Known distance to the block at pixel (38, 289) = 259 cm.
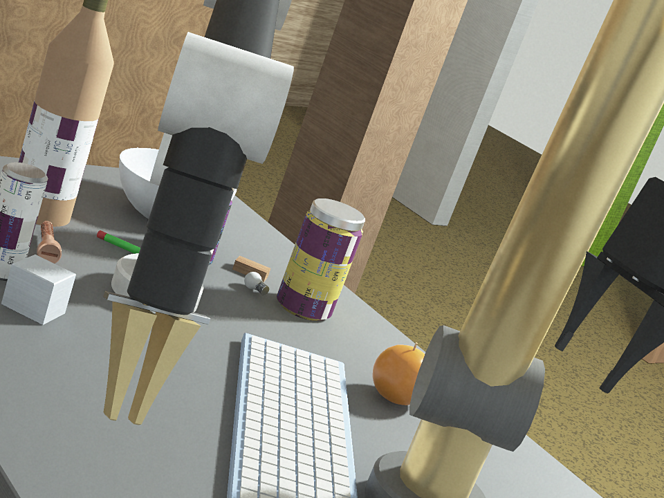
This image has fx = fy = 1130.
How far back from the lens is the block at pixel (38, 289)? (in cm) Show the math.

Distance from the camera = 259.0 cm, as given
Answer: 259.0 cm
